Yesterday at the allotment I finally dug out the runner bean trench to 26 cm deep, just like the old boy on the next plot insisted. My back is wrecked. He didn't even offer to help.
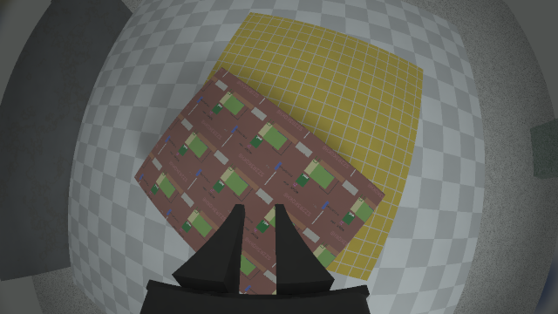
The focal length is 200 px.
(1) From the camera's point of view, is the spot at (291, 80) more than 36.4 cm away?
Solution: No
